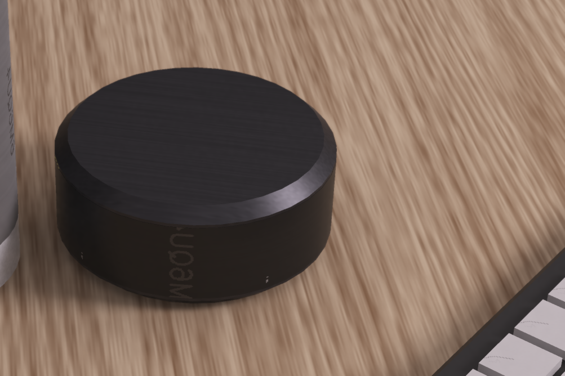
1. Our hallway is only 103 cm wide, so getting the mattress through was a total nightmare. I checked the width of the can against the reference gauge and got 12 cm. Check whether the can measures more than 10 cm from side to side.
Yes.
